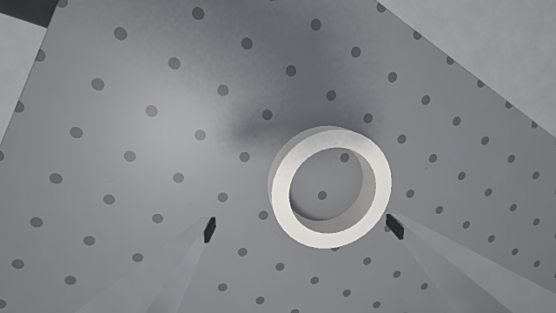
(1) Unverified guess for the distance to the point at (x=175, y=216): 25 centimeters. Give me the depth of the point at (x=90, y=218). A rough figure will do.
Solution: approximately 23 centimeters
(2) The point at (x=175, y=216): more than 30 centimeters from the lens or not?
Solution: no
